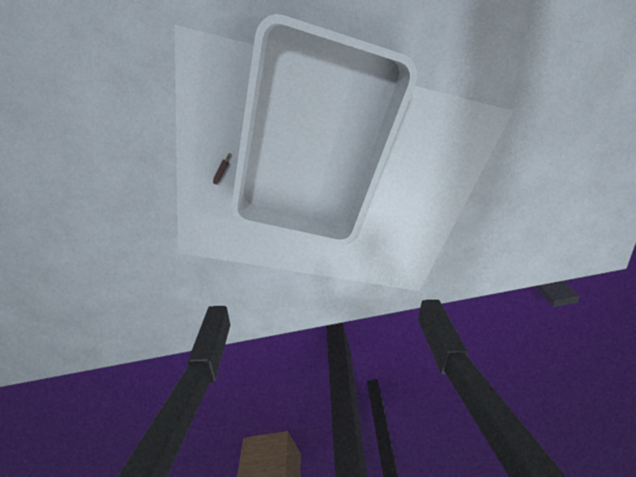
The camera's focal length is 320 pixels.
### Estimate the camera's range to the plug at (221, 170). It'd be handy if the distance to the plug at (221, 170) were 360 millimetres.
Roughly 446 millimetres from the viewpoint.

